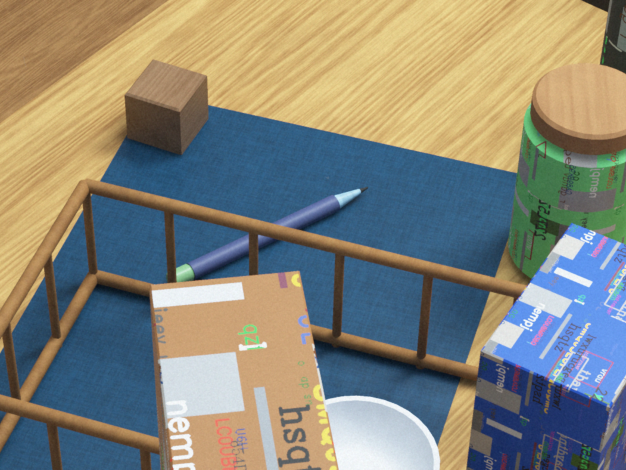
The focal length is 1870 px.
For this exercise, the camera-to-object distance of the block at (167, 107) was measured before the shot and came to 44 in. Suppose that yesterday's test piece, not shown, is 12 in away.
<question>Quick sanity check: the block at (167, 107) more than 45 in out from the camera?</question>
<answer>no</answer>
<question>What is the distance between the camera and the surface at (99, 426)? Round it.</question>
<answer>35 in</answer>
